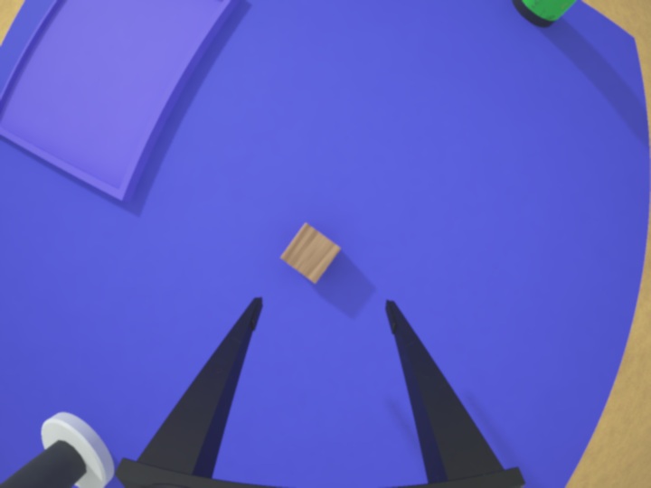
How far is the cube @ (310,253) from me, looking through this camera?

~204 mm

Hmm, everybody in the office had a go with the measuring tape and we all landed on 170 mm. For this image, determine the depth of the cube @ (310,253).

170 mm

